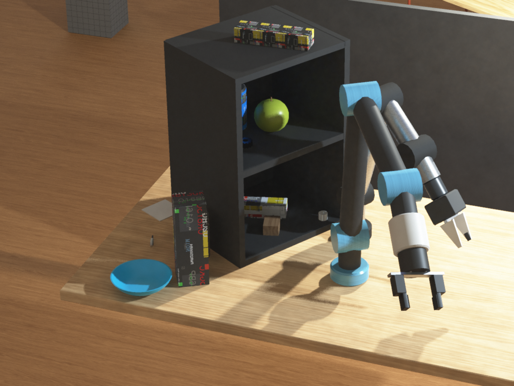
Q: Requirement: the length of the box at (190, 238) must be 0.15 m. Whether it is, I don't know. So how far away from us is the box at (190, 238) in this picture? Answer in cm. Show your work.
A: Physical size: about 22.6 cm
Opposite edges: (188, 192), (193, 285)
Apparent size = sqrt((193 - 188)^2 + (285 - 192)^2) = 93 px
Focal length: about 1520 px
Distance from the camera = focal length * physical size / apparent size = 1520 * 22.6 / 93 = 369.4 cm
